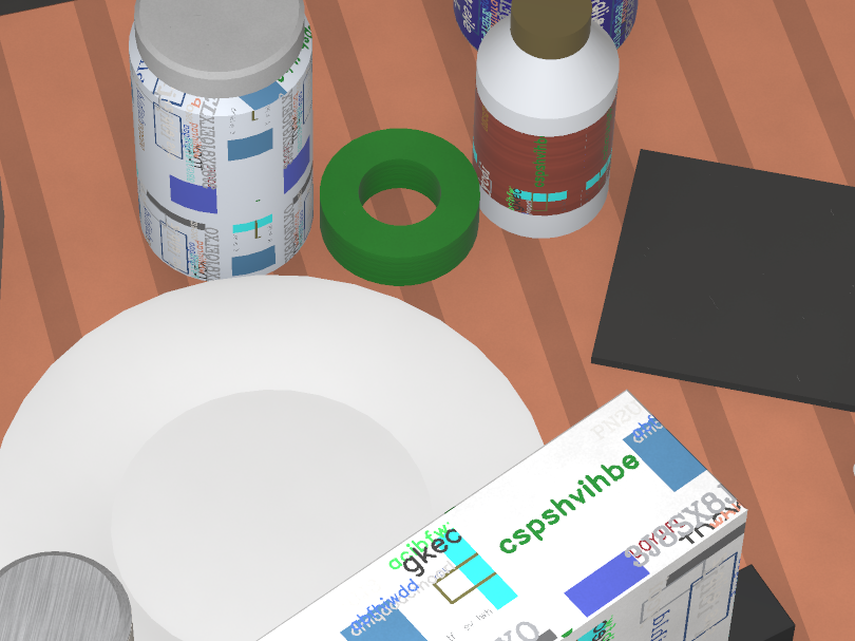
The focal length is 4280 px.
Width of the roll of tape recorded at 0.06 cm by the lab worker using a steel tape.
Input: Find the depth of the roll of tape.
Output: 1.64 m.
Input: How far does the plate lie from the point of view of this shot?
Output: 1.61 m.
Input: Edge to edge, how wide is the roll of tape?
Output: Roughly 0.06 m. The 0.06 cm figure must have the wrong number or unit.
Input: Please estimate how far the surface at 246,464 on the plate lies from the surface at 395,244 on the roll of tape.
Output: 0.11 m.
